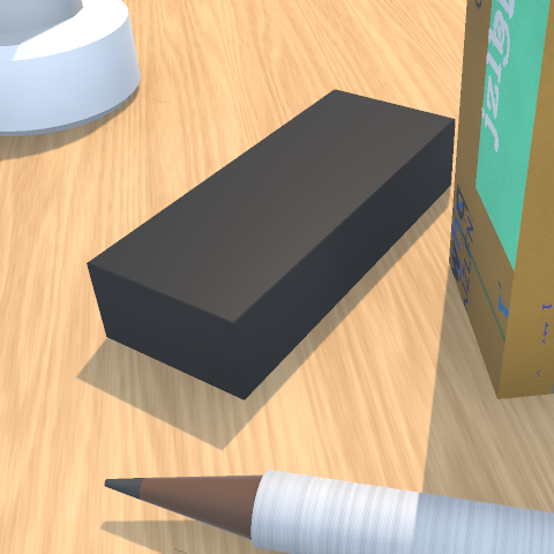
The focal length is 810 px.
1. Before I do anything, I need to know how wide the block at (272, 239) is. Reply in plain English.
The block at (272, 239): about 0.051m.
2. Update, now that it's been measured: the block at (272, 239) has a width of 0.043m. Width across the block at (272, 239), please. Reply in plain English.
0.043m
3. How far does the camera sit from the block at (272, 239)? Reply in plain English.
It's 0.173m away.
